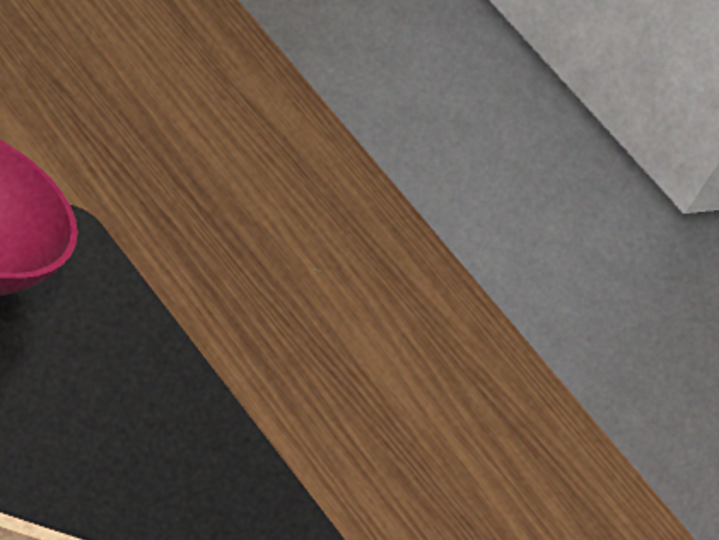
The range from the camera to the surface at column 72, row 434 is 126 centimeters.
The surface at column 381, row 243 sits 148 centimeters from the camera.
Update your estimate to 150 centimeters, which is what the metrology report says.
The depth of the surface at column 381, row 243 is 150 centimeters.
